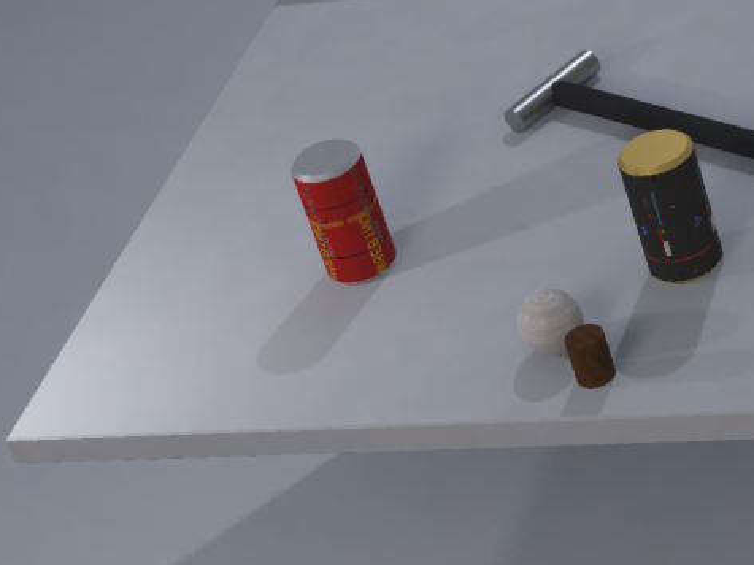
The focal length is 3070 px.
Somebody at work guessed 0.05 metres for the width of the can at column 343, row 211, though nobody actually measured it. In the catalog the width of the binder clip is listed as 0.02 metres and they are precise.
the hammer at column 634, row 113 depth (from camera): 2.87 metres
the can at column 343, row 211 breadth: 0.06 metres
